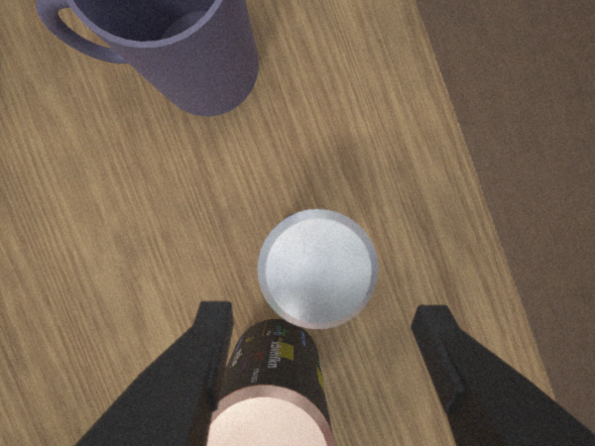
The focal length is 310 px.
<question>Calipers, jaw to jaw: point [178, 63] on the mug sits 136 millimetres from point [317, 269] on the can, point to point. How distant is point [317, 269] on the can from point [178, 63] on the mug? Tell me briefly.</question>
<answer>Straight line: 136 millimetres.</answer>
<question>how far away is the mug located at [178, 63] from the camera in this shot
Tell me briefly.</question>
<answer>Depth: 171 millimetres.</answer>
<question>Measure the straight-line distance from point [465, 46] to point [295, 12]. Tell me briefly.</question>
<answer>Straight line: 917 millimetres.</answer>
